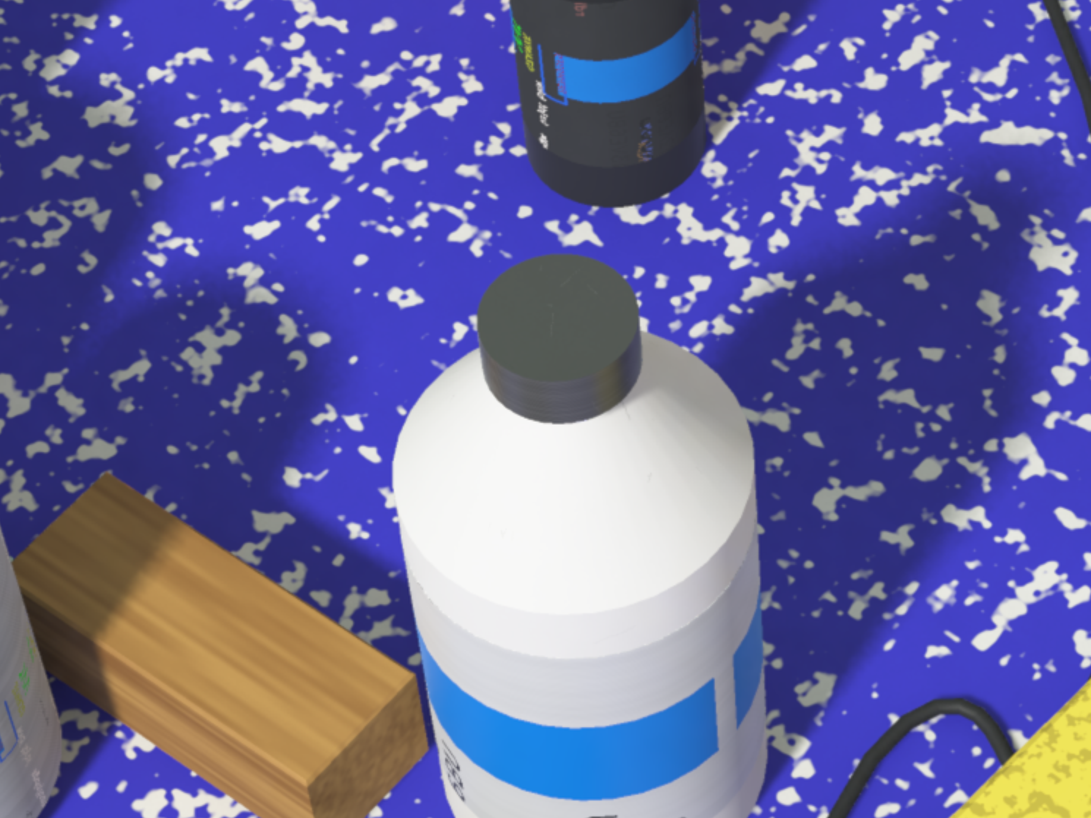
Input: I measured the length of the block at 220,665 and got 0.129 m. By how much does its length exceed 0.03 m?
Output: That would be 0.099 m.
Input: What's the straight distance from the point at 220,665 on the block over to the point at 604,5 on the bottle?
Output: I get 0.239 m.
